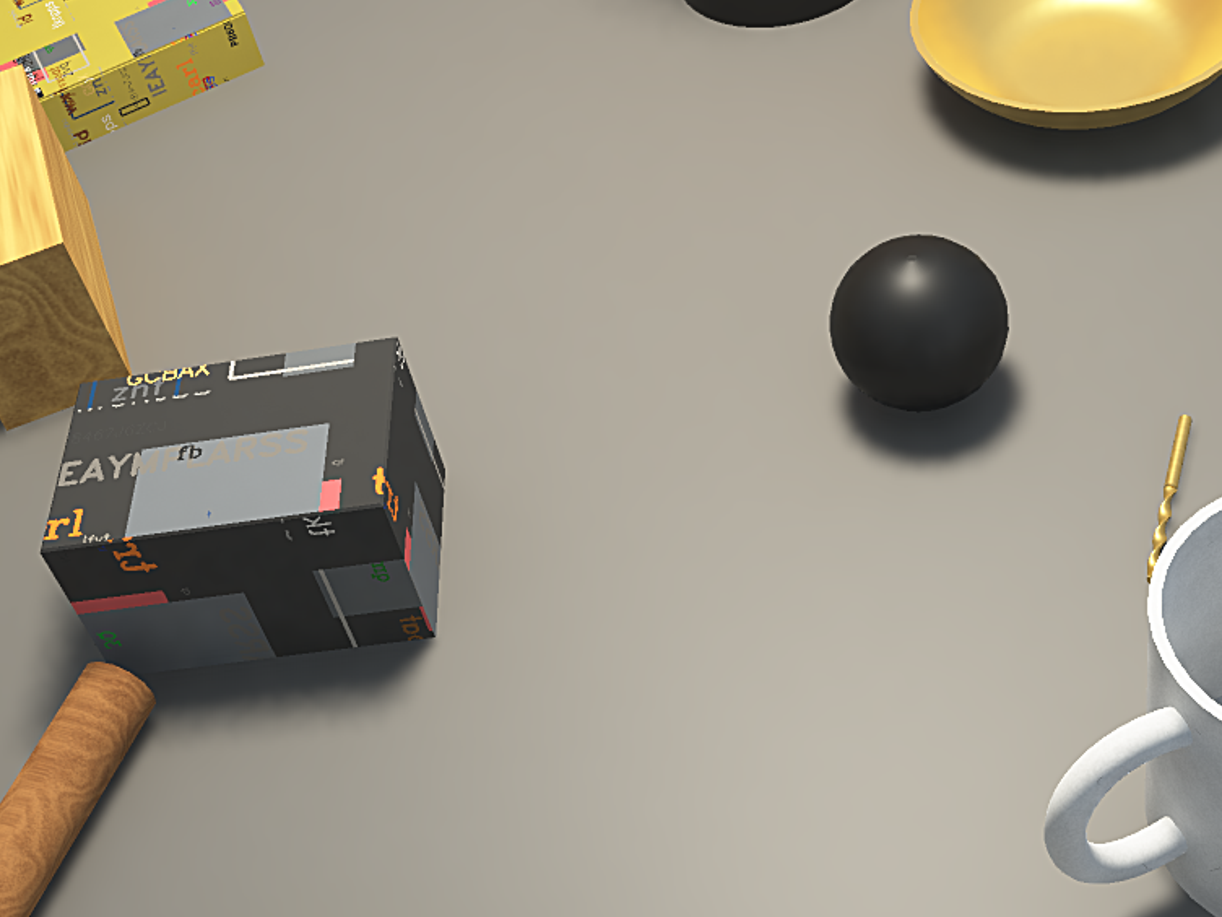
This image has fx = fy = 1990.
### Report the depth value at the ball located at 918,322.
0.613 metres

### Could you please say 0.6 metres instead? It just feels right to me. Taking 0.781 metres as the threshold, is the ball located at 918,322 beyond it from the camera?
no

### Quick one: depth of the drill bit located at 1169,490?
0.607 metres

